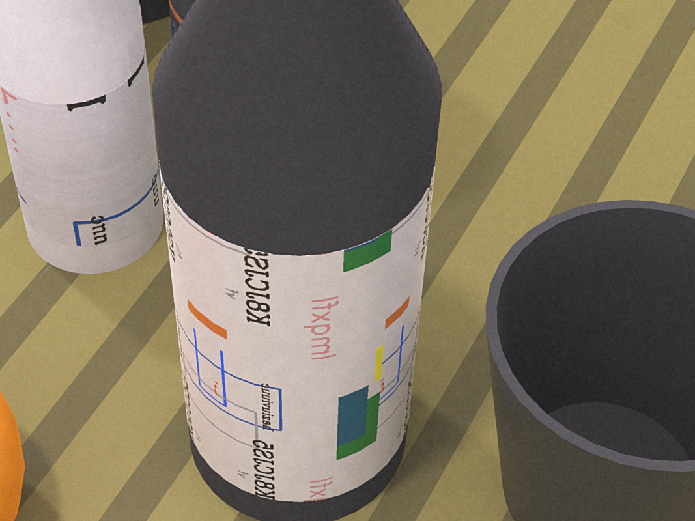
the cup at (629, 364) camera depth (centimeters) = 46.2
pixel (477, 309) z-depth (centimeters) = 50.2
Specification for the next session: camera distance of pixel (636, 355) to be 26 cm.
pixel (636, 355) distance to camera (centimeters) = 45.9
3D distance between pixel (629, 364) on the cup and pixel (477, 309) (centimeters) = 6.2
